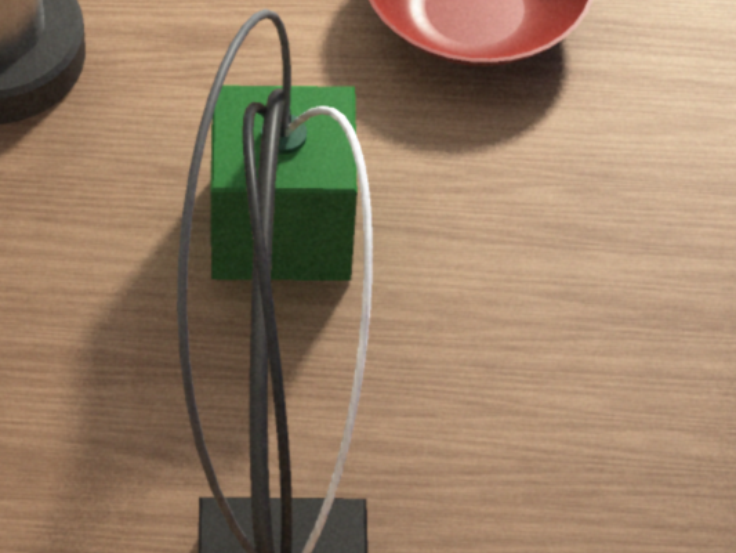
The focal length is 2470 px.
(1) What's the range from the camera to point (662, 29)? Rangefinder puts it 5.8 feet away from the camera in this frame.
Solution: 5.8 feet
